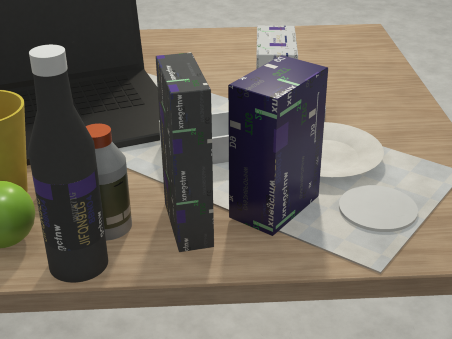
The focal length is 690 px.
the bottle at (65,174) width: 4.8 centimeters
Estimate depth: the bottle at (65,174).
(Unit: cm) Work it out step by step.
Physical span ~ 4.8 cm (from the question)
Opposite edges: (31, 167), (95, 159)
Apparent span = sqrt((95 - 31)**2 + (167 - 159)**2) = 64 px
Distance = focal length * physical span / apparent span = 690 * 4.8 / 64 = 51.8 cm
